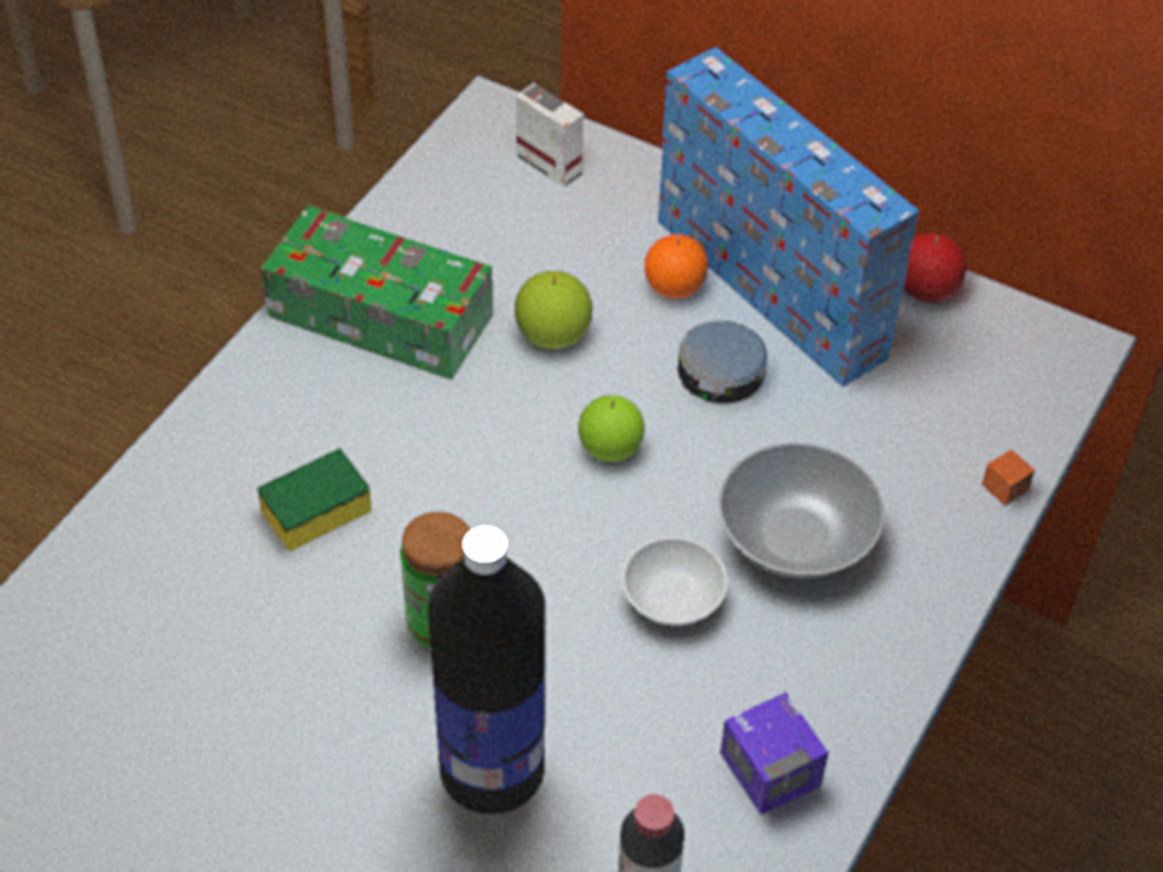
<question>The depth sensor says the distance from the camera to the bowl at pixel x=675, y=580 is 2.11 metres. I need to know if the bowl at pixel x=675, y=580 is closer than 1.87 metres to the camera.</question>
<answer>No</answer>
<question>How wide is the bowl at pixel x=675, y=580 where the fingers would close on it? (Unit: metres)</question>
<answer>0.11 metres wide.</answer>
